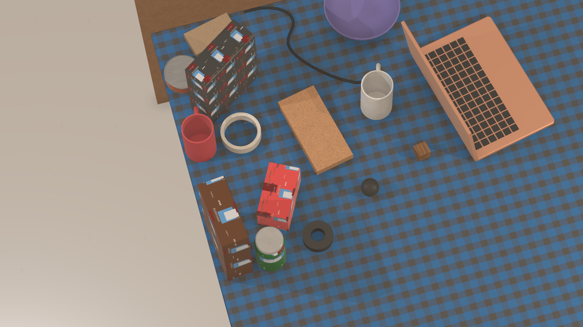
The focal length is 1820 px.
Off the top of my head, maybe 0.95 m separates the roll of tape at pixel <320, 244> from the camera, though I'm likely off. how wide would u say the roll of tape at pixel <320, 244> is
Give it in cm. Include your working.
Depth ≈ 401.7 cm
Opposite edges: (302, 236), (333, 236)
Span in pixels = 333 − 302 = 31 px
Real span = depth × span in pixels / focal length = 401.7 × 31 / 1820 = 6.8 cm
